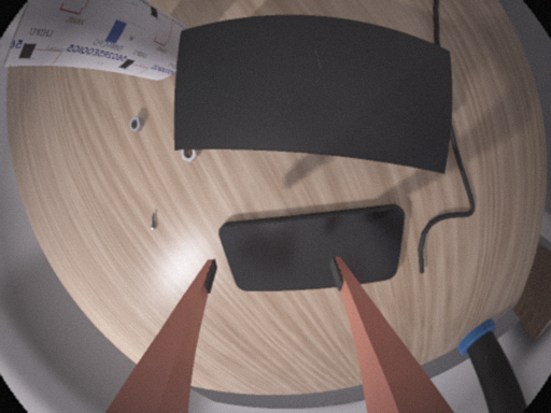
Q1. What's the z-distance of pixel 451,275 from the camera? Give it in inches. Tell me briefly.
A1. Along the camera's viewing axis, pixel 451,275 is 5.9 inches out.

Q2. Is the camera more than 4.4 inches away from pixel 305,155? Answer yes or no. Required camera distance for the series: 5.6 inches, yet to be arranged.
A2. Yes.

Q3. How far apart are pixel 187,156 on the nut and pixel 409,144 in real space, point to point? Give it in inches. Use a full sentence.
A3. Measured point to point, pixel 187,156 on the nut and pixel 409,144 are 5.8 inches apart.

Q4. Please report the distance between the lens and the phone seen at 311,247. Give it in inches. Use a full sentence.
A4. The phone seen at 311,247 is at a depth of 5.9 inches.

